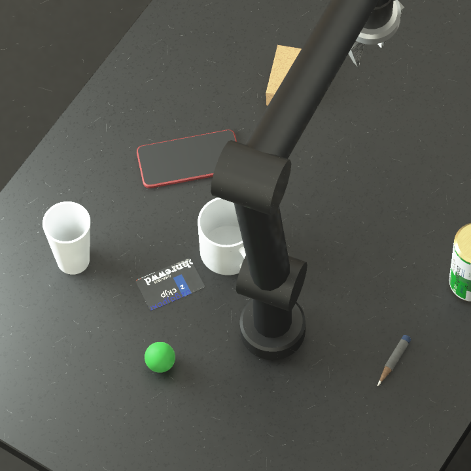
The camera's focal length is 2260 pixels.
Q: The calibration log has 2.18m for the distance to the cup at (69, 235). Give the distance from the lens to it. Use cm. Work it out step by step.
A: Depth = 218.0 cm, as given
Answer: 218.0 cm
